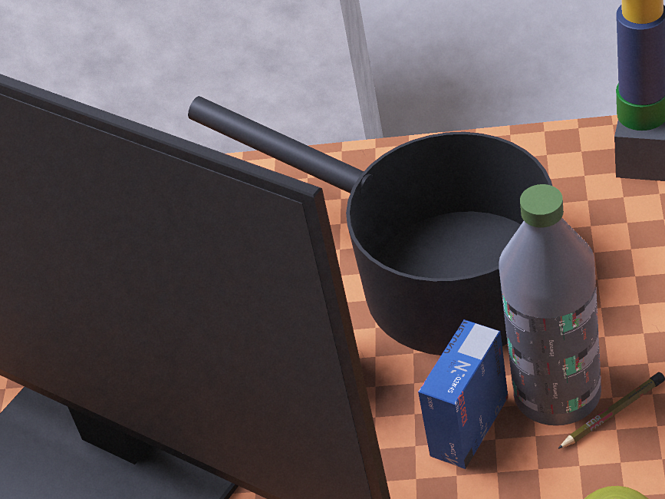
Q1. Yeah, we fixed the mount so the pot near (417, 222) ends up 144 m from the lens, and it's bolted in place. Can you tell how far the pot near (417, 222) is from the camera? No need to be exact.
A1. It looks closer to 144 cm, so I'd double-check that 144 m.

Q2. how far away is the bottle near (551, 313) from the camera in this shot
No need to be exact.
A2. About 118 cm.

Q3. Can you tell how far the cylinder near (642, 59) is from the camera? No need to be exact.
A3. About 136 cm.

